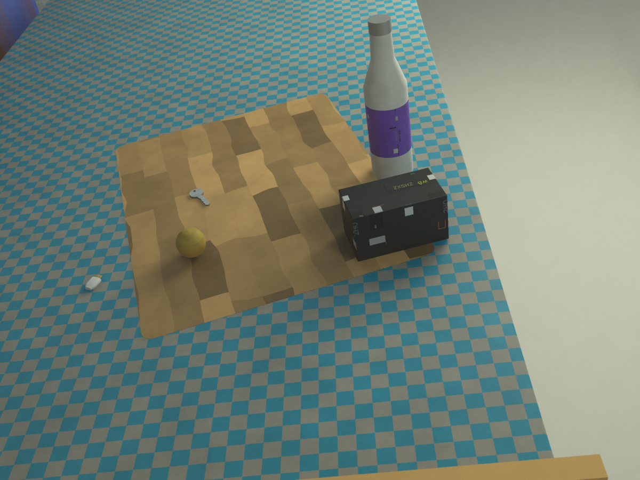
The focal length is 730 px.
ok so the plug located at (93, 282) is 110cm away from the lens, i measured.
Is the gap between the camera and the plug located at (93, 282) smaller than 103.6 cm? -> Nope.
